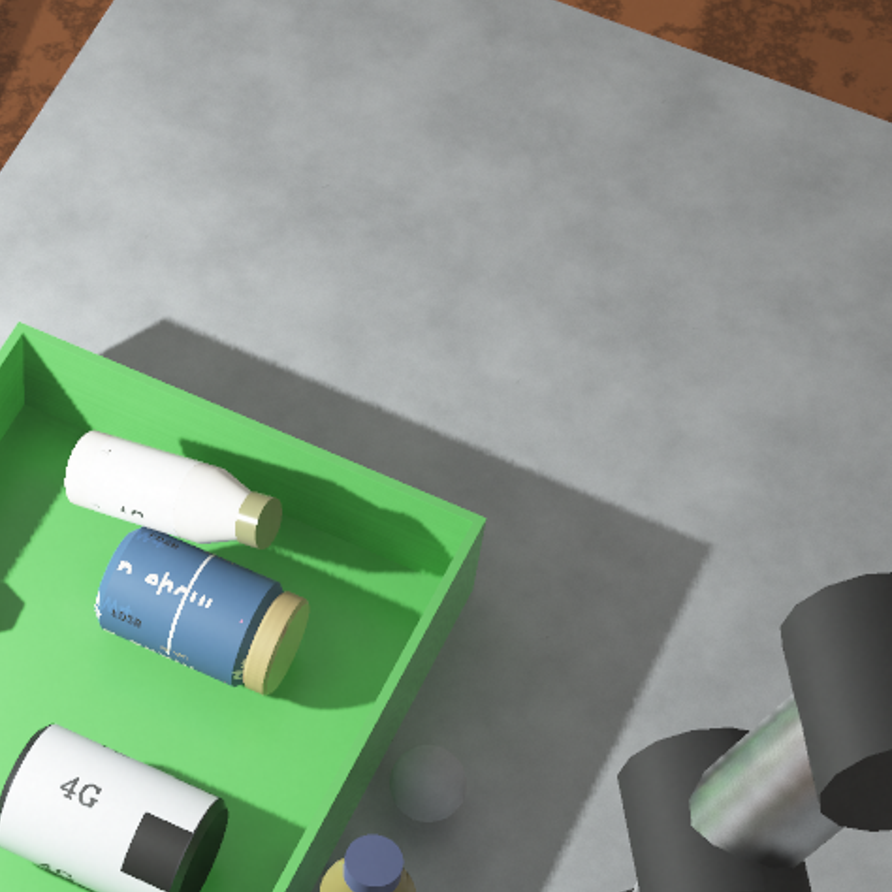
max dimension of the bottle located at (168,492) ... 0.4 ft
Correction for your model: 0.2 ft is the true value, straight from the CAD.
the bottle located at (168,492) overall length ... 0.2 ft
